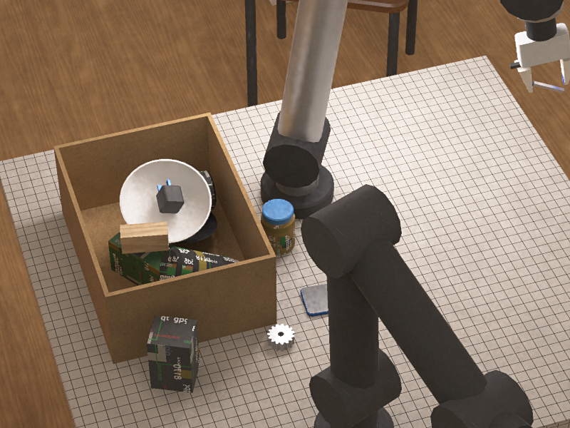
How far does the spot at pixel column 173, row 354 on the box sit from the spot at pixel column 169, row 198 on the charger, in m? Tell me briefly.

Around 0.33 meters.

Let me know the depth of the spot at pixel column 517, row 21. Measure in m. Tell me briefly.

About 4.95 meters.

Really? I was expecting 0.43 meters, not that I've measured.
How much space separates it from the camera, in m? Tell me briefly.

4.95 meters from the camera.

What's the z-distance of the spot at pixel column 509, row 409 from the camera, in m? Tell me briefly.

Its depth is about 2.4 meters.

